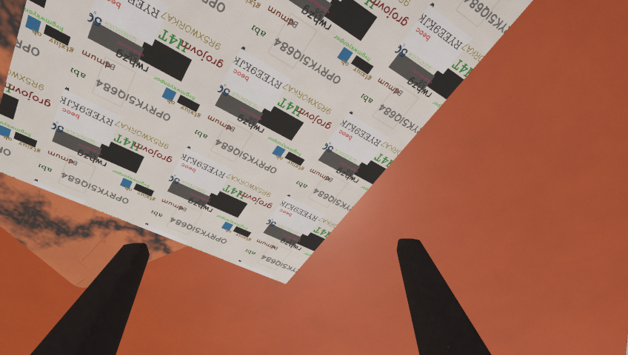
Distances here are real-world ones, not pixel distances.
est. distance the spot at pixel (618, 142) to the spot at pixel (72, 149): 0.339 m
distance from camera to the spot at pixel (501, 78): 0.23 m
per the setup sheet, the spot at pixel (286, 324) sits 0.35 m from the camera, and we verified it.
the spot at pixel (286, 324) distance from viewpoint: 0.35 m
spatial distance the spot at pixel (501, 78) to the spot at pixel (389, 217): 0.116 m
